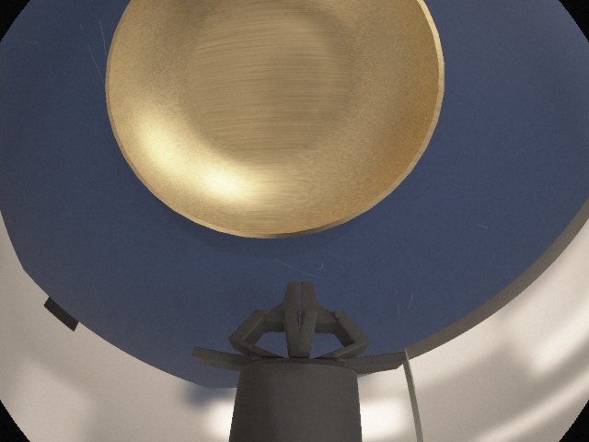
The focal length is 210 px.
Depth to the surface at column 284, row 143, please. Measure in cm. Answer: The depth of the surface at column 284, row 143 is 11.2 centimeters.
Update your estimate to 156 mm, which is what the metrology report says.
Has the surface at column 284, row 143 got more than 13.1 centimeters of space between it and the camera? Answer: yes
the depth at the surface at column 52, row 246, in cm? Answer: Relative to the camera, the surface at column 52, row 246 sits at a depth of 25.4 centimeters.
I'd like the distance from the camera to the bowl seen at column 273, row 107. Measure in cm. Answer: The camera is separated from the bowl seen at column 273, row 107 by 14 centimeters.
